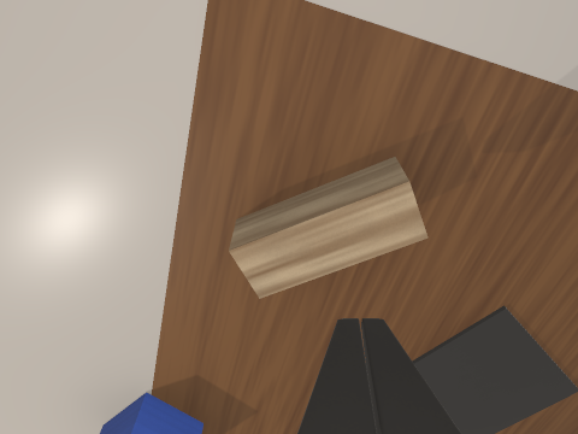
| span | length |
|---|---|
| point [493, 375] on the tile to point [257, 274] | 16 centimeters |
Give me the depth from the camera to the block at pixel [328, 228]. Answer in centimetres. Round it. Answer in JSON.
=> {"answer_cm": 15}
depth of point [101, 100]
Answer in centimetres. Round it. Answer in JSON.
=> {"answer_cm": 16}
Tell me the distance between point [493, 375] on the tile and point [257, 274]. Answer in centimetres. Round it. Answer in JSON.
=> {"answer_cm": 16}
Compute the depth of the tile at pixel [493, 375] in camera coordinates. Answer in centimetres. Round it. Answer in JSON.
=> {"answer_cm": 23}
